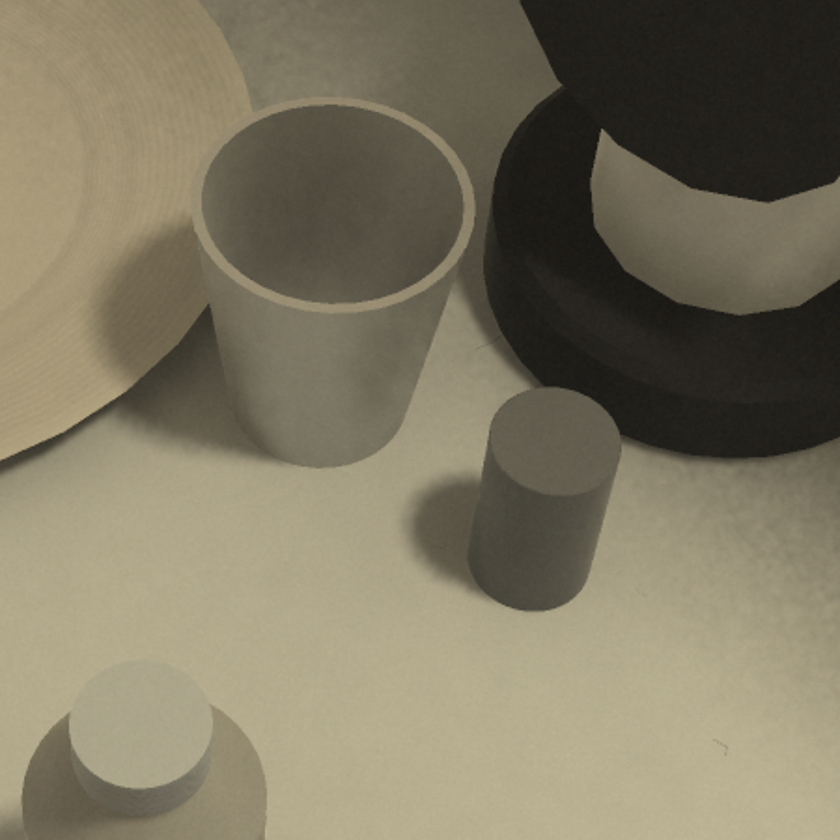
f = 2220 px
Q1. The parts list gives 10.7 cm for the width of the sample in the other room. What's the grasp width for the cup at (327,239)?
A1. about 6.8 cm

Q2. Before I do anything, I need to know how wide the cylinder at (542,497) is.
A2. about 3.3 cm

